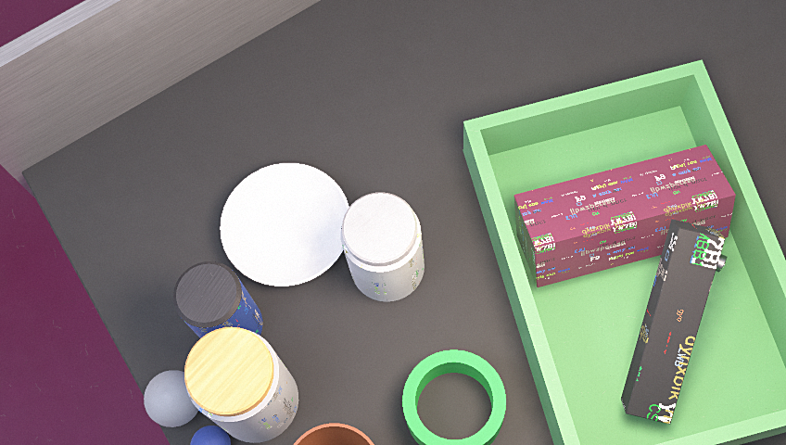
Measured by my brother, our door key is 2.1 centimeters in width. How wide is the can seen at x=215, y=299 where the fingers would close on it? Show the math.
Depth ≈ 99.9 cm
Opposite edges: (173, 301), (251, 297)
Apparent span = √((251 - 173)² + (301 - 297)²) = 78 px
Focal length ≈ 1040 px
Real span = depth · apparent span / focal length = 99.9 · 78 / 1040 = 7.5 cm
